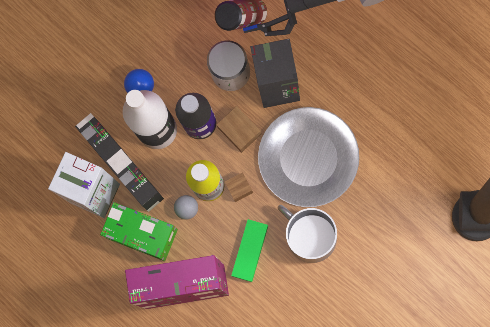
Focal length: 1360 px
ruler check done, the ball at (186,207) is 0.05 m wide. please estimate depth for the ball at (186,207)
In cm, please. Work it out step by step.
Physical size = 5.0 cm (given)
Endpoints: (177, 215), (194, 198)
Apparent size = sqrt((194 - 177)^2 + (215 - 198)^2) = 24 px
Depth = focal length * physical size / apparent size = 1360 * 5.0 / 24 = 283.3 cm
